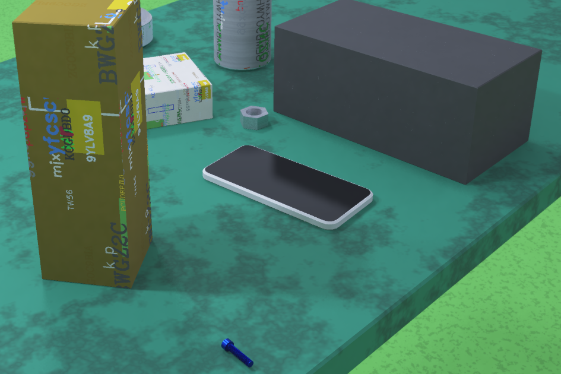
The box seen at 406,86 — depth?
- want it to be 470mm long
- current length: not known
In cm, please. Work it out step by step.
Physical size ≈ 25.1 cm
Edge pixels: (274, 57), (530, 124)
Size in pixels = √((530 - 274)² + (124 - 57)²) = 265 px
Focal length ≈ 920 px
Depth = focal length · physical size / size in pixels = 920 · 25.1 / 265 = 87.1 cm
